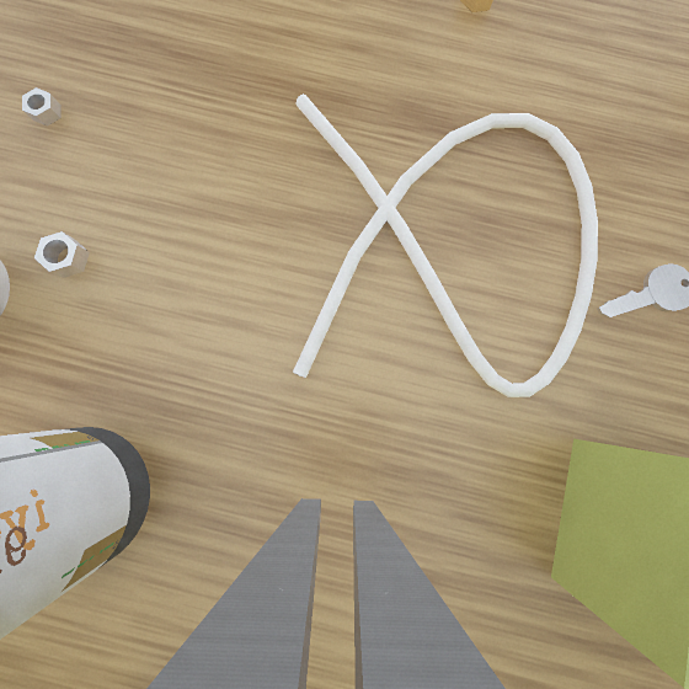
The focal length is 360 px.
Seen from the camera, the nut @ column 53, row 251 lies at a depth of 16.1 centimetres.
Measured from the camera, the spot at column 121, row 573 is 14.6 centimetres away.
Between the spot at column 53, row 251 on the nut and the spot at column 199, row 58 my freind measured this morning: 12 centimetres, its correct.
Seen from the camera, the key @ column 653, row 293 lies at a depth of 16.7 centimetres.
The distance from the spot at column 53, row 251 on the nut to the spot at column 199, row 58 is 12 centimetres.
